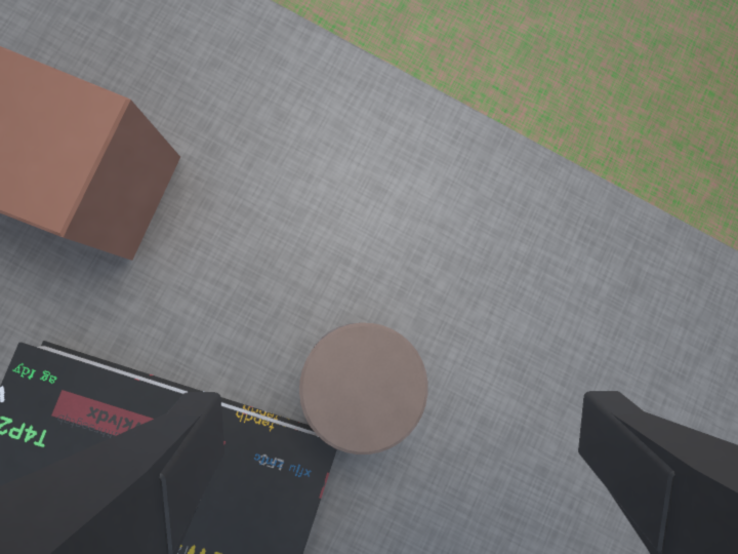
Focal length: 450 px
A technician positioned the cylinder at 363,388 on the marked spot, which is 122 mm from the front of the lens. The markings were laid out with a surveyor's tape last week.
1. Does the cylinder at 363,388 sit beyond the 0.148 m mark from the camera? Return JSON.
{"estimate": false}
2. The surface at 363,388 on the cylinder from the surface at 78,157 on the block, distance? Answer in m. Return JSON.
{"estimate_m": 0.093}
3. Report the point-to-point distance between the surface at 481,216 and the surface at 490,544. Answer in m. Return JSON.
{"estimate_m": 0.112}
